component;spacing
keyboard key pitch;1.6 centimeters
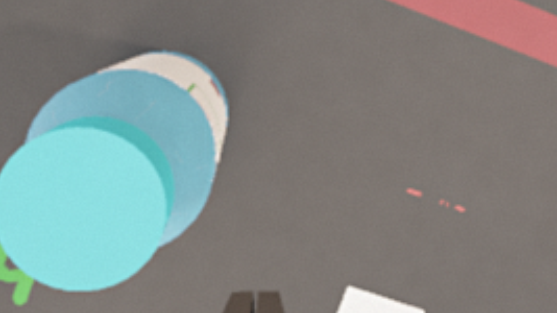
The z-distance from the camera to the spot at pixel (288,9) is 22.9 centimeters.
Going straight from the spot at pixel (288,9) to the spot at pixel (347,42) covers 2.4 centimeters.
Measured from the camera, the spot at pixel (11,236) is 12.4 centimeters away.
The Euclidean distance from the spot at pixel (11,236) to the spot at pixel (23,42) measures 12.3 centimeters.
